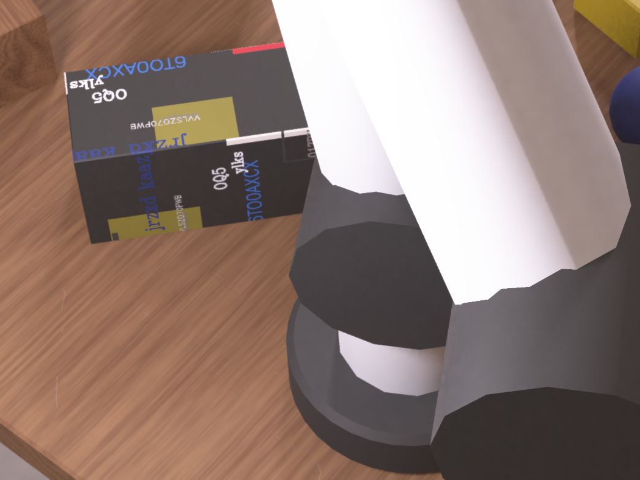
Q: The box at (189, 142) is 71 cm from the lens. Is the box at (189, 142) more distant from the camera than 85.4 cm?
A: no
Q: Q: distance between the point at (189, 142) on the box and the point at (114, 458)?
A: ~12.3 cm
